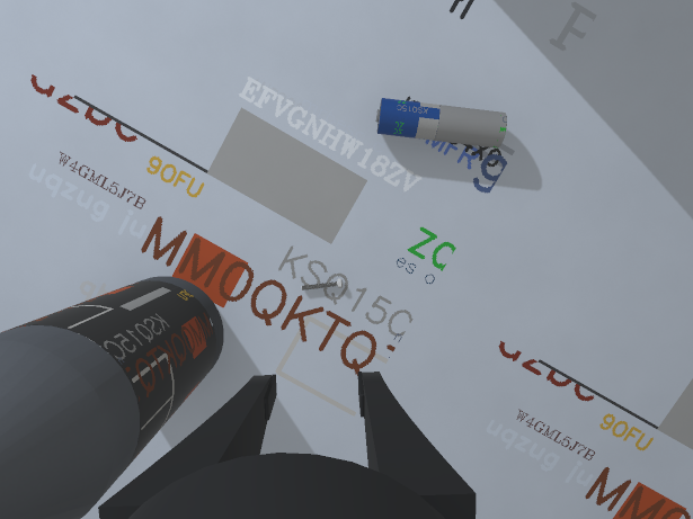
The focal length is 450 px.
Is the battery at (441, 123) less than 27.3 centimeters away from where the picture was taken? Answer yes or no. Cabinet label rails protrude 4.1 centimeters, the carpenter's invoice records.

Yes.

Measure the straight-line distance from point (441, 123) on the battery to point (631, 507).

The 3D distance between point (441, 123) on the battery and point (631, 507) comes to 25.6 centimeters.

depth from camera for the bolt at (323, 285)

Along the camera's viewing axis, the bolt at (323, 285) is 25.6 centimeters out.

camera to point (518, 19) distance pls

The camera is separated from point (518, 19) by 23.9 centimeters.

